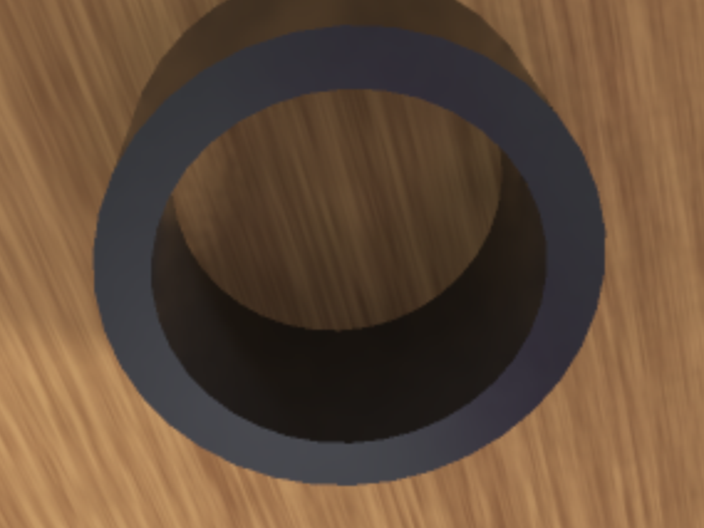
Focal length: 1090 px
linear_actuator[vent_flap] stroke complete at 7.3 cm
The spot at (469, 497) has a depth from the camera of 29.6 cm.
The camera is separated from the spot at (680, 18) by 24.2 cm.
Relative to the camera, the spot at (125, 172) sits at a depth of 19.8 cm.
